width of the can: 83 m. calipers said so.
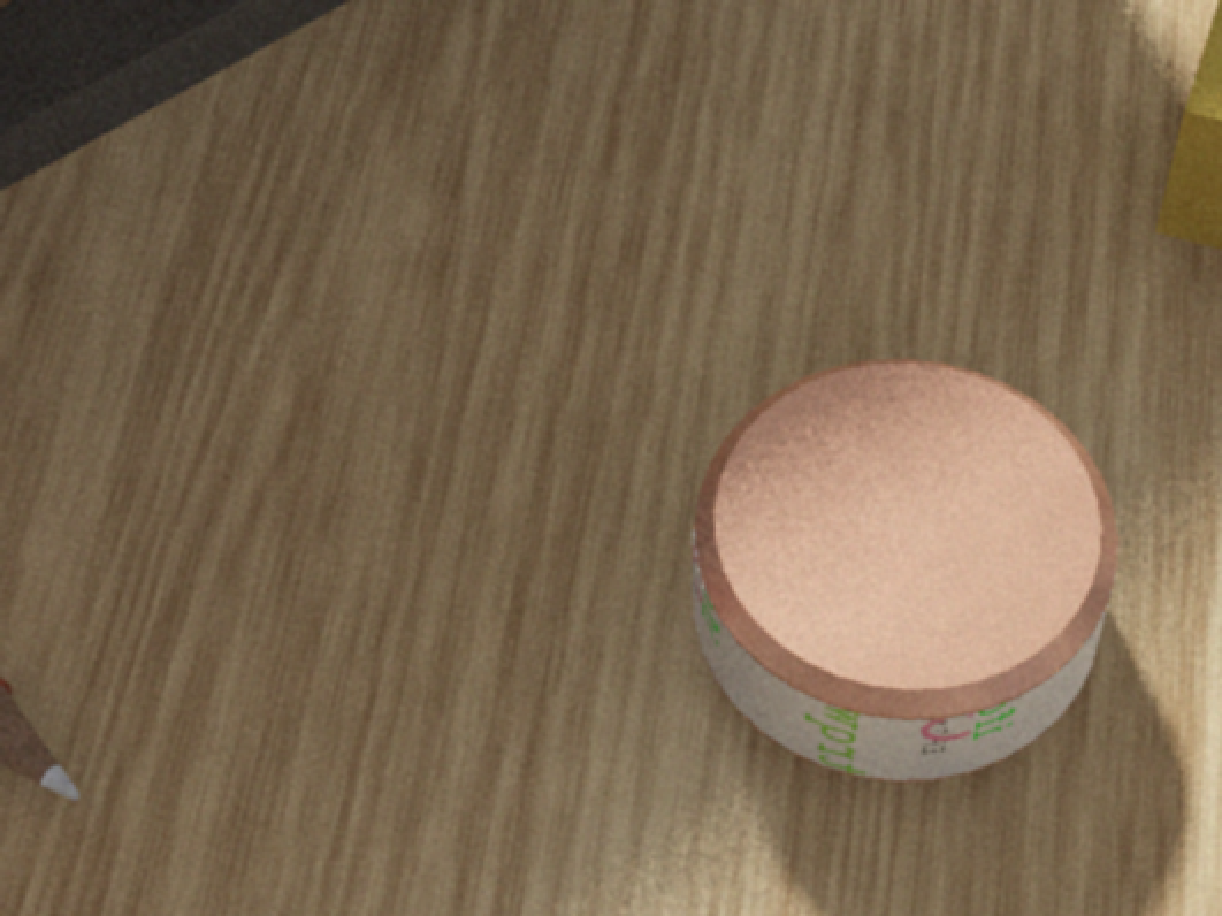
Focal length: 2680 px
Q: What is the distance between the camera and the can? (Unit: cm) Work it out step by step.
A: 83 m can't be right, so I'll go by the picture.
True span ≈ 8.3 cm
Opposite edges: (693, 570), (1114, 570)
Apparent span = 1114 - 693 = 421 px
Distance from the camera = focal length × true span / apparent span = 2680 × 8.3 / 421 = 52.8 cm
